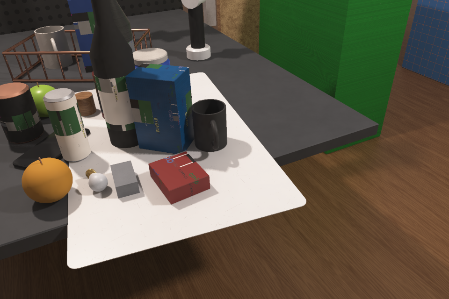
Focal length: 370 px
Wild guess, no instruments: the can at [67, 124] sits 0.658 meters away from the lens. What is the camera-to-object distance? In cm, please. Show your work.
Physical size ≈ 5.2 cm
Endpoints: (53, 129), (82, 120)
Size in pixels = √((82 − 53)² + (129 − 120)²) = 30 px
Depth = focal length × physical size ÷ size in pixels = 370 × 5.2 ÷ 30 = 64.1 cm
